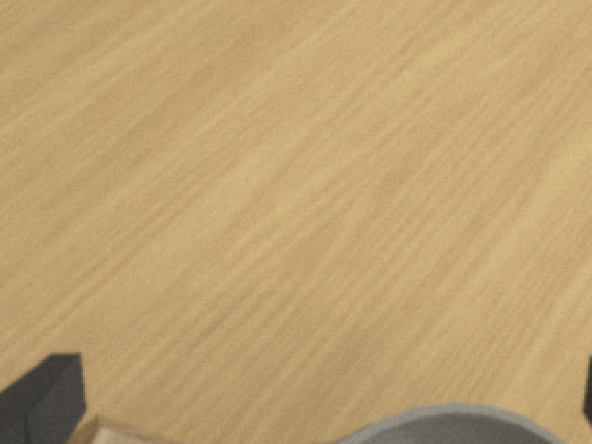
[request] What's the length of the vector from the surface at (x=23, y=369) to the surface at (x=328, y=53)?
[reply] 15.2 cm or so.
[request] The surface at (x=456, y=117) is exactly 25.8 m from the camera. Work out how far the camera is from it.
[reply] 25.8 m can't be right. It looks like about 25.8 cm.
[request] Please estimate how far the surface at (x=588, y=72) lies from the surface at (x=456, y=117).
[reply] Roughly 8.2 cm in a straight line.
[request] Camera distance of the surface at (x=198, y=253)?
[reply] It's about 21.7 cm away.
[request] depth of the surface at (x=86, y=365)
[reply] Roughly 20.3 cm from the viewpoint.
